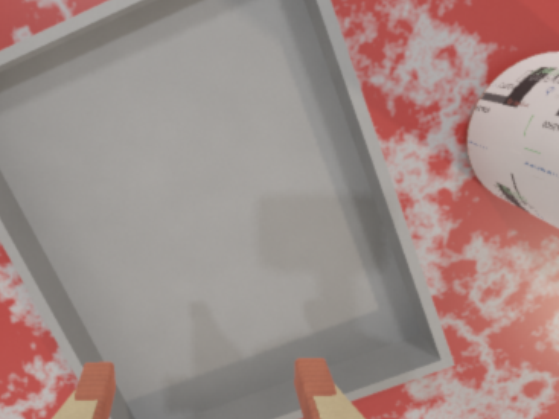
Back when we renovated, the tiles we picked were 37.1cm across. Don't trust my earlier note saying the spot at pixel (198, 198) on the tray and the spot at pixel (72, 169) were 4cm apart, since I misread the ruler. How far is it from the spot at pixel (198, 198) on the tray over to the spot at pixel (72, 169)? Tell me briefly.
I'd say 5.8cm.

